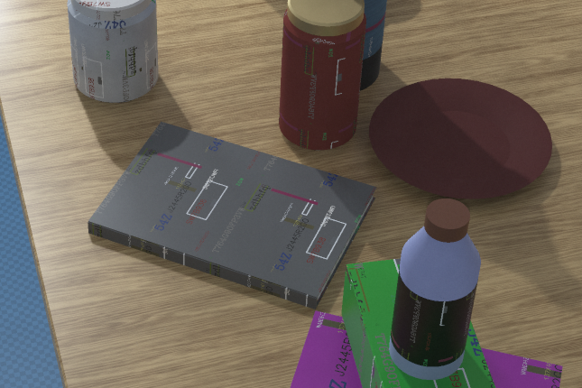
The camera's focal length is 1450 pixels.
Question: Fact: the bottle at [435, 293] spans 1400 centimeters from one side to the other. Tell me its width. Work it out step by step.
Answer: 1400 centimeters can't be right, so I'll go by the picture.
Distance from the camera ≈ 102.5 cm
Edge pixels: (397, 282), (474, 295)
Size in pixels = √((474 − 397)² + (295 − 282)²) = 78 px
Real size = distance from the camera × size in pixels ÷ focal length = 102.5 × 78 ÷ 1450 = 5.5 cm
